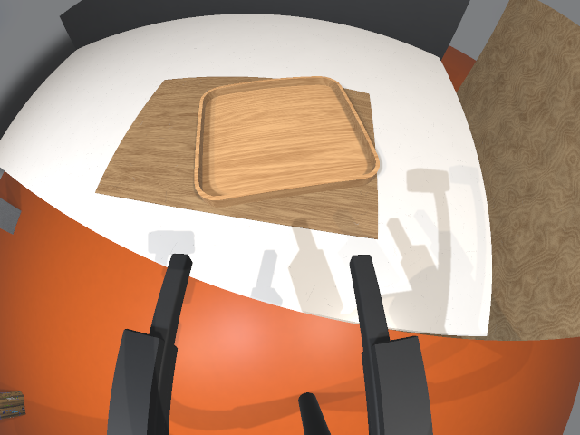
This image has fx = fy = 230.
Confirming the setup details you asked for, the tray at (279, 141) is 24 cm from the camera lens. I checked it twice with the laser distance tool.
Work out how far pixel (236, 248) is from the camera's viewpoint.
19.7 cm

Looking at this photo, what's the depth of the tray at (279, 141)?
24 cm

